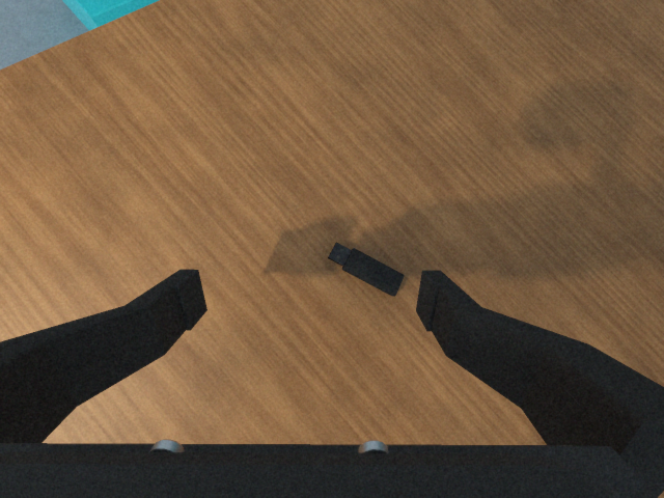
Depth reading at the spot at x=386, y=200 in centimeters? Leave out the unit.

17.7

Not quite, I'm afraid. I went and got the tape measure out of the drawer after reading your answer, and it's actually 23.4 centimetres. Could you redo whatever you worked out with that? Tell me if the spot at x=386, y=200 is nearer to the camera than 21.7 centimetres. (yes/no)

No

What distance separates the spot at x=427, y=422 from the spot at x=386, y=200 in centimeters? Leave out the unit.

20.1

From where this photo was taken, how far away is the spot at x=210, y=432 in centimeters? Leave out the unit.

17.5

